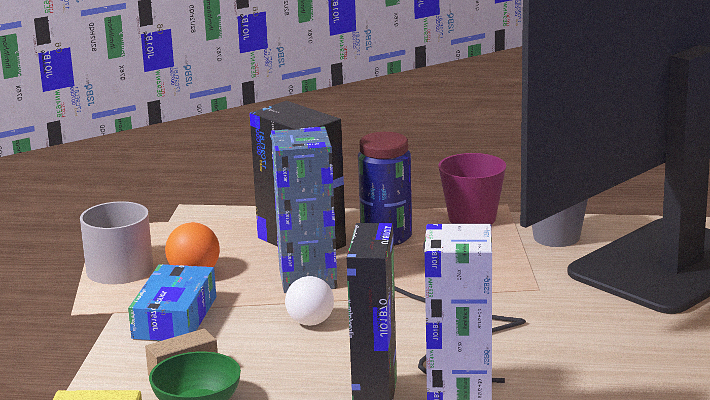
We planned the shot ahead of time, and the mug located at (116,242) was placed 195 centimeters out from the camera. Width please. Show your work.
Depth = 195.0 cm (your figure)
Edges: (83, 246), (150, 239)
Span in the image = √((150 − 83)² + (246 − 239)²) = 67 px
Focal length ≈ 1500 px
Physical span = depth × span in the image / focal length = 195.0 × 67 / 1500 = 8.7 cm
